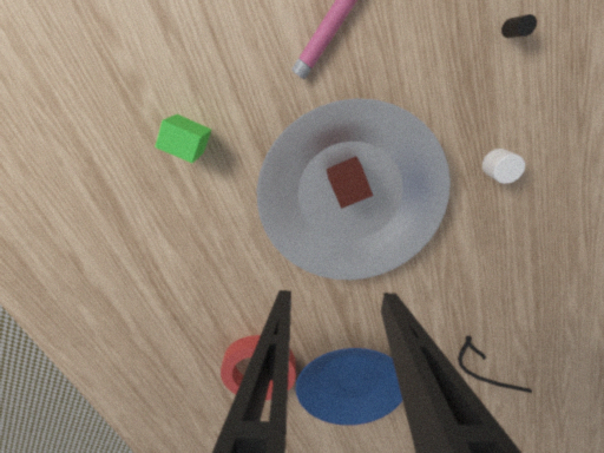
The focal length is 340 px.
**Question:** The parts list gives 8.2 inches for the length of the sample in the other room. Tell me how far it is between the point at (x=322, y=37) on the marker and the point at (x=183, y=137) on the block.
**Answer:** 6.3 inches

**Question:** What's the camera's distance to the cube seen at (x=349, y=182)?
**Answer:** 13.8 inches

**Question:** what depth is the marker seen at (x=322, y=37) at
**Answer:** 12.4 inches

